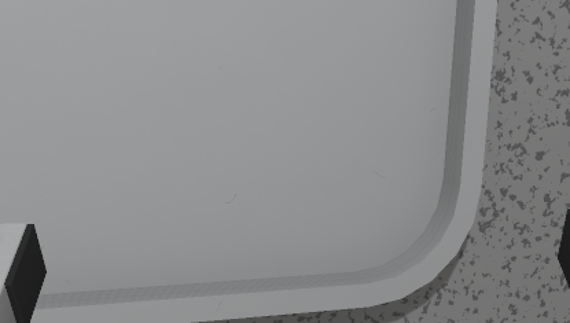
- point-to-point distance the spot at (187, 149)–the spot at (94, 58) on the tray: 0.037 metres.
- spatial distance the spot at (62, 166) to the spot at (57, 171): 0.002 metres.
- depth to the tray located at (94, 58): 0.227 metres.
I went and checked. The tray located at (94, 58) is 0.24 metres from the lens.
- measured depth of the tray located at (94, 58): 0.24 metres.
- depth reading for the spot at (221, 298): 0.256 metres.
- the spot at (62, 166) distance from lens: 0.244 metres.
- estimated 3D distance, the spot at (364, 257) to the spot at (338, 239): 0.012 metres.
